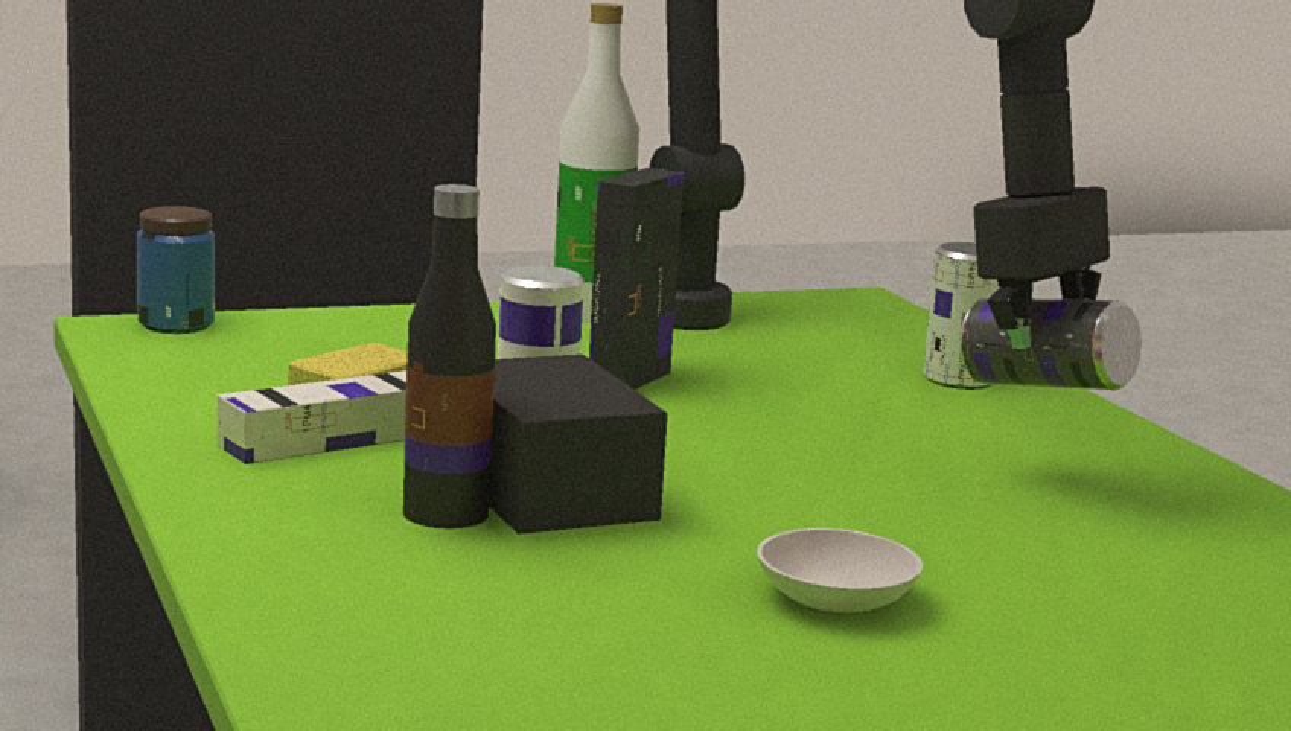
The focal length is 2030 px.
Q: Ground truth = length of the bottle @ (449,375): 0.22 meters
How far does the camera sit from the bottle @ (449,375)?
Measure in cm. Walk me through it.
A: Physical span ≈ 22.0 cm, as given
Endpoints: (444, 528), (457, 185)
Apparent span = √((457 - 444)² + (528 - 185)²) = 343 px
Depth = focal length · physical span / apparent span = 2030 · 22.0 / 343 = 130.2 cm
